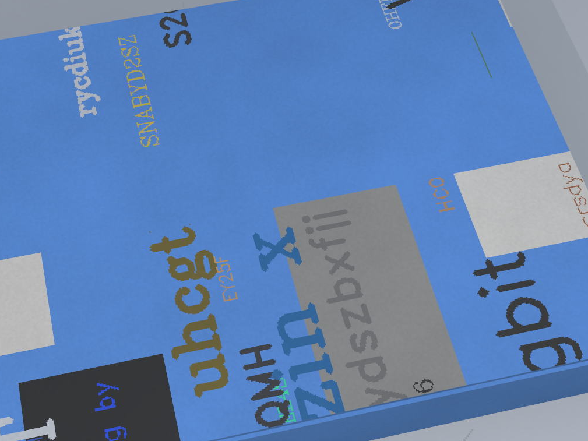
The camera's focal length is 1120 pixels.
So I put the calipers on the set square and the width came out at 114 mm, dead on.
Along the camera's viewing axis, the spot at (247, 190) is 272 mm out.
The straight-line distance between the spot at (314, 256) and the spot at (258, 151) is 33 mm.
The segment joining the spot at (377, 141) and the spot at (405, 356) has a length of 59 mm.
